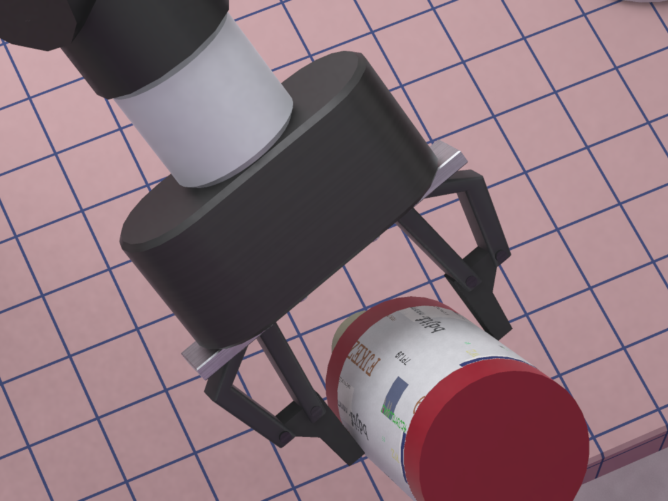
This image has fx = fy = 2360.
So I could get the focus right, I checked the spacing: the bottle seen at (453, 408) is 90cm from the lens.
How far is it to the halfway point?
45cm.
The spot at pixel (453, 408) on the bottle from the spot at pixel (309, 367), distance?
About 28.5cm.
